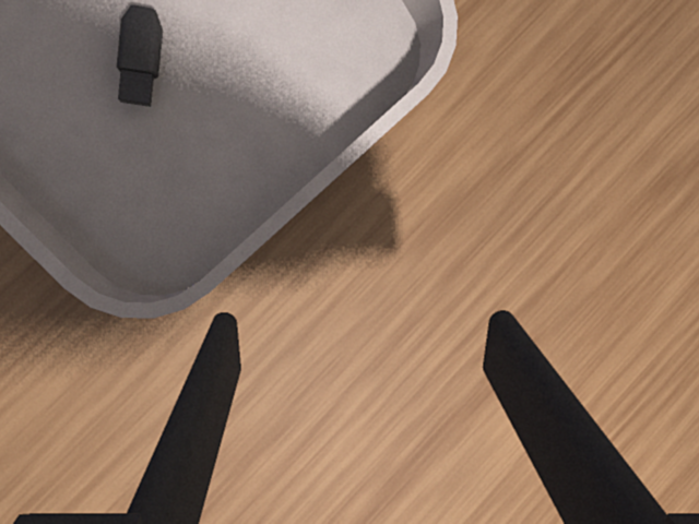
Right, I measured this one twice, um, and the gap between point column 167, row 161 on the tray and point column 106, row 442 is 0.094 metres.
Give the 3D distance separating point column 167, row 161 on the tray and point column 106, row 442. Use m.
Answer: 0.094 metres
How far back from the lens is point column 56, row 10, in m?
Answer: 0.14 metres
